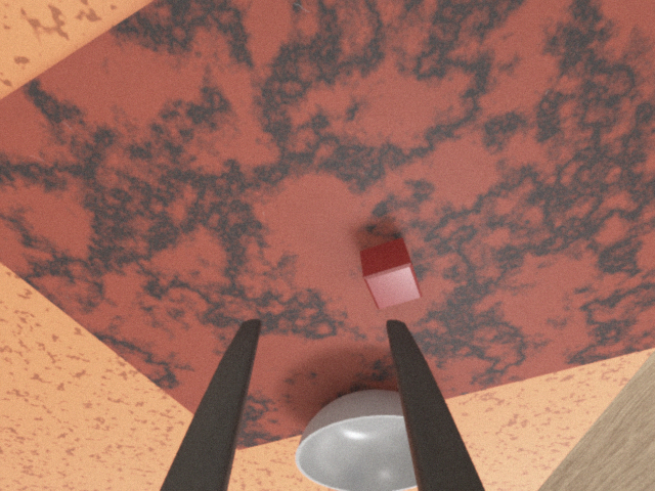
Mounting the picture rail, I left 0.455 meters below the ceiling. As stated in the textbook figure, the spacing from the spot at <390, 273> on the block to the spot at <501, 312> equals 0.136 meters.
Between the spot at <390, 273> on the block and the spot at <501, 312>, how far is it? It's 0.136 meters, as stated.
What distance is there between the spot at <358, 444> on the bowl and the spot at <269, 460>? Straight line: 0.136 meters.
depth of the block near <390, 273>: The depth is 0.244 meters.
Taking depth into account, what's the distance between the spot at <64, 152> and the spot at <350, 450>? 0.404 meters
